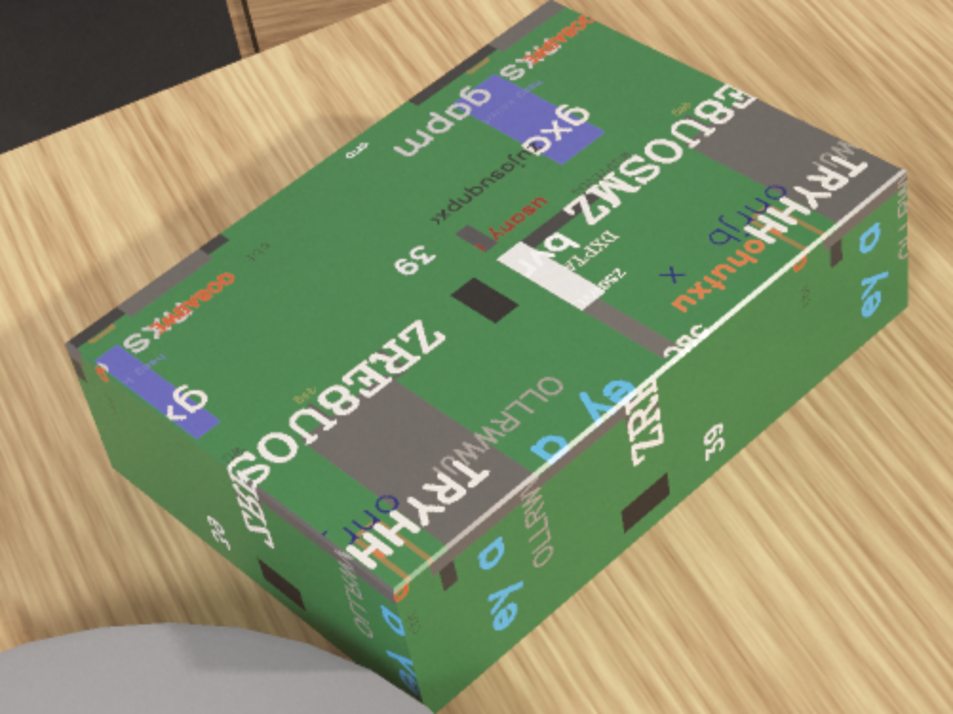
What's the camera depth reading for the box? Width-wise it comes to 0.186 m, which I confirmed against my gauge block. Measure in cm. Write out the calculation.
Physical span ≈ 18.6 cm (from the question)
Edges: (220, 554), (751, 97)
Span in the image = √((751 - 220)² + (554 - 97)²) = 701 px
Focal length ≈ 2200 px
Depth = focal length × physical span / span in the image = 2200 × 18.6 / 701 = 58.4 cm
